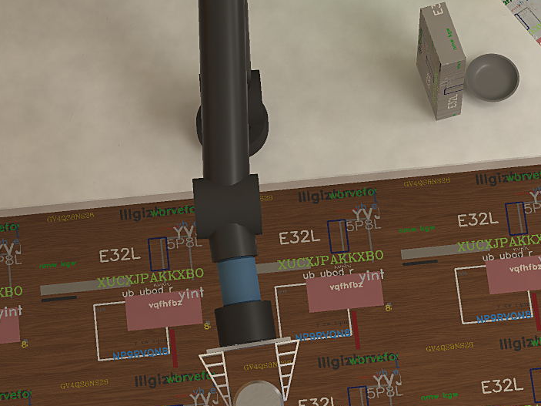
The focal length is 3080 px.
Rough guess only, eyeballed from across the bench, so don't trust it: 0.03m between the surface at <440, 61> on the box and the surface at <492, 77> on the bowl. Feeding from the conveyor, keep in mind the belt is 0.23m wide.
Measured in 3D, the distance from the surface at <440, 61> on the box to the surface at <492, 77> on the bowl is 0.2m.
